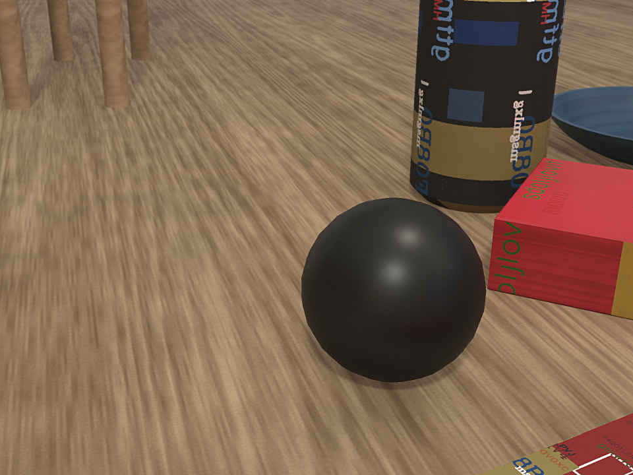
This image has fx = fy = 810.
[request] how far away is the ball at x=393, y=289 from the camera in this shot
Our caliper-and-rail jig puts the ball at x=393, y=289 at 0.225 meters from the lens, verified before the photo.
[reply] From what you told me, 0.225 meters.
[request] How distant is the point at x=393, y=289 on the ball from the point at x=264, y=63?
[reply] I get 0.521 meters.
